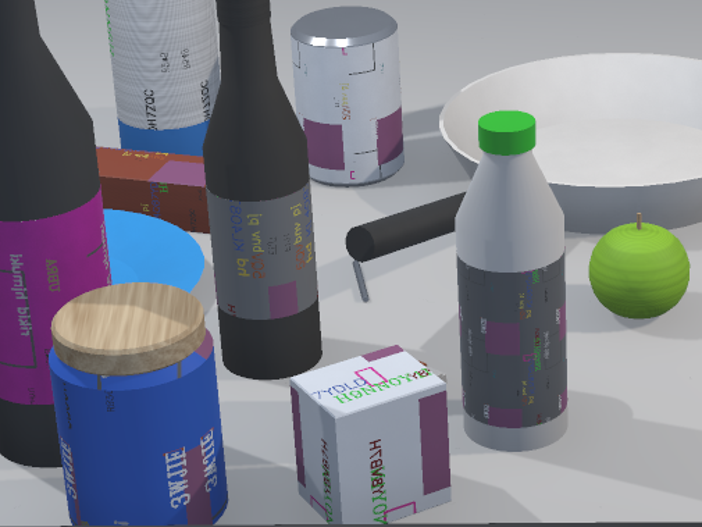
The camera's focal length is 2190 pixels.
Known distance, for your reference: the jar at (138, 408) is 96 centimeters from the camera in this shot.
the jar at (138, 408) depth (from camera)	96 centimeters.
